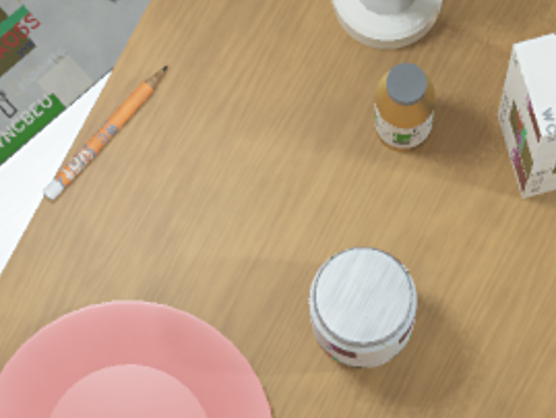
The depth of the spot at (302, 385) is 2.12 m.
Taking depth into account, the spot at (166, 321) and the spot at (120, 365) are 0.05 m apart.
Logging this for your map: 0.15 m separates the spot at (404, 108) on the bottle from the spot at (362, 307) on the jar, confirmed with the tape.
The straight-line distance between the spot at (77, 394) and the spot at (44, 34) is 0.8 m.
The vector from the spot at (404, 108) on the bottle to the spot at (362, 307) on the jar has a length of 0.15 m.
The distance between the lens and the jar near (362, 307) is 1.99 m.
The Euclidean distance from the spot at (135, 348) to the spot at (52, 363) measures 0.06 m.
